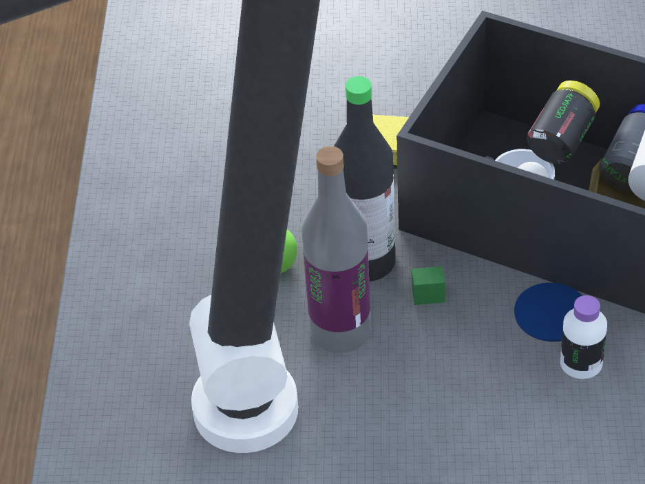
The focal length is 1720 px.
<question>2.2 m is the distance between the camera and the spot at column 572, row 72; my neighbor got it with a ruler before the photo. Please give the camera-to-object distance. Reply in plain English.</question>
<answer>That's given as 2.2 m.</answer>
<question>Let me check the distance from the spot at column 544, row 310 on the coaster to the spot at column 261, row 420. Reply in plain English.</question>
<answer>0.38 m</answer>
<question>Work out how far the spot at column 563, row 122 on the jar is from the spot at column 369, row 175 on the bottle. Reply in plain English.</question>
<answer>It comes to 0.26 m.</answer>
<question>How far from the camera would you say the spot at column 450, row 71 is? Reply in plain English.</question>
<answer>2.14 m.</answer>
